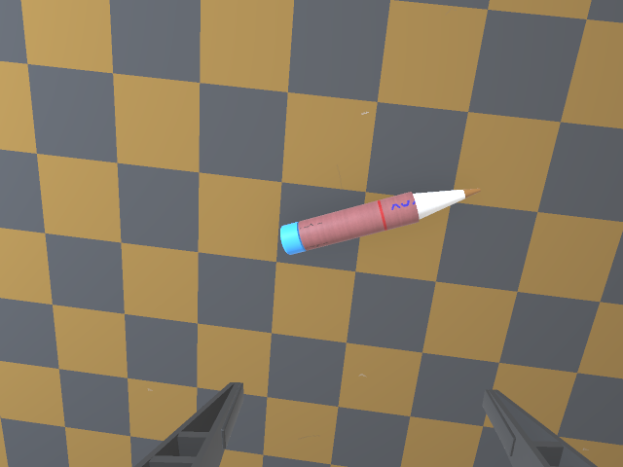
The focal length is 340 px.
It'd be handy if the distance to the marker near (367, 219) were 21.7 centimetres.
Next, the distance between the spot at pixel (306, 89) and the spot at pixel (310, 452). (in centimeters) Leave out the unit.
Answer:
24.8
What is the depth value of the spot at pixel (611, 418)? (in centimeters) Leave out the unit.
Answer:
21.2
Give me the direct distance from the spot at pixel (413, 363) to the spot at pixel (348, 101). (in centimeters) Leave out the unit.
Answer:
17
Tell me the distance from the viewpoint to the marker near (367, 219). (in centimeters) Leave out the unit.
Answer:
18.6
